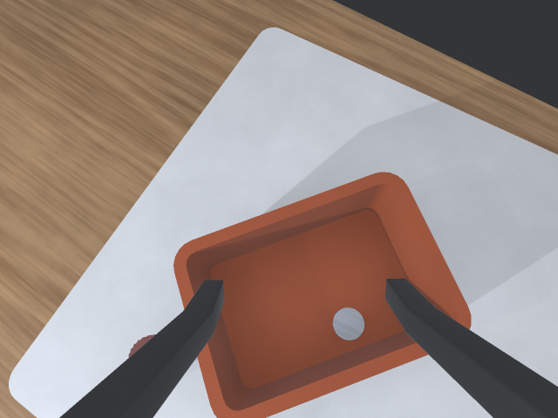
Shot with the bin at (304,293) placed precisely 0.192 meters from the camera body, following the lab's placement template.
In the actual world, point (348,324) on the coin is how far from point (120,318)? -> about 0.124 meters
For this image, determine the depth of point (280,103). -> about 0.228 meters
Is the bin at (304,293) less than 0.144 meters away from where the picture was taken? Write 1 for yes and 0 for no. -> 0
